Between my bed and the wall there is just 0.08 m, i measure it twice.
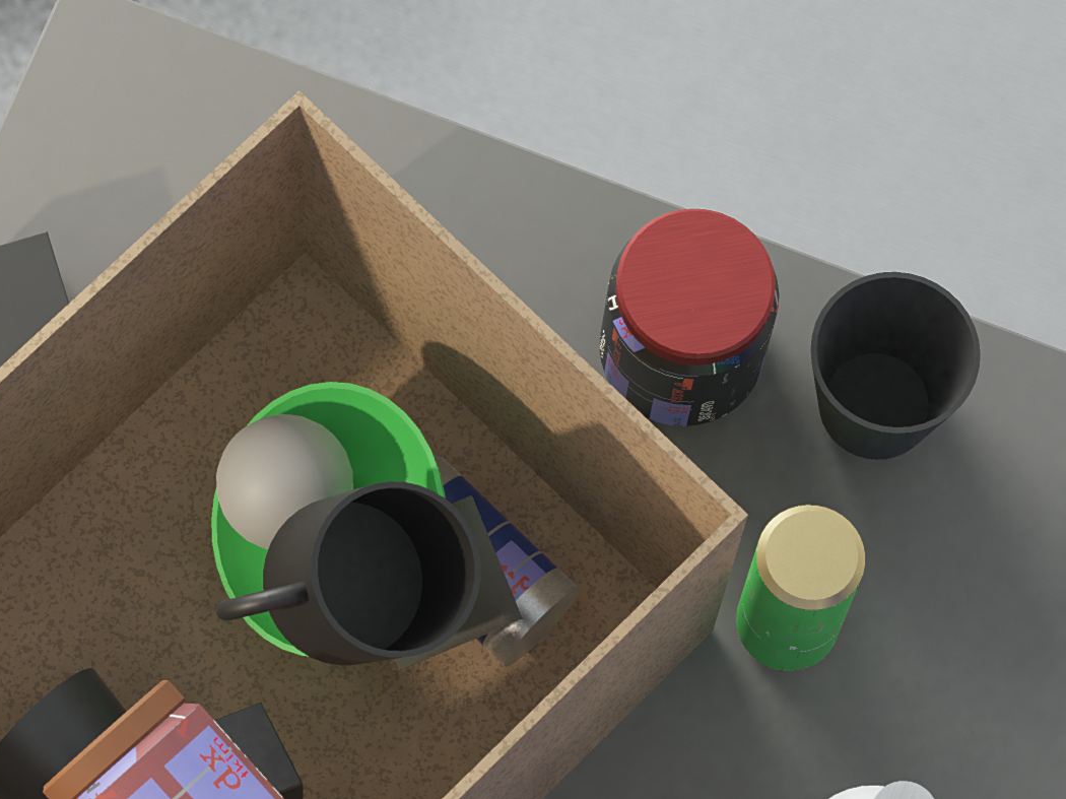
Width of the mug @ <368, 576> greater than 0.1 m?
no
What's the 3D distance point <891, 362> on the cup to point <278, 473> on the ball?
~0.35 m
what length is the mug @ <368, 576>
~0.12 m
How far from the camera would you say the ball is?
~2.22 m
